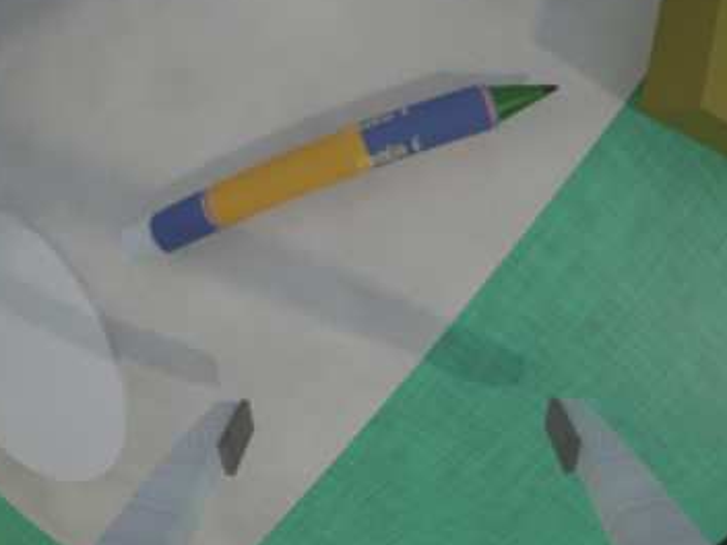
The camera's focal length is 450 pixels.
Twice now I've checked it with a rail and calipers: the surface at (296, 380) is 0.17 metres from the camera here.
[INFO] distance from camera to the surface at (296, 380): 0.17 metres.
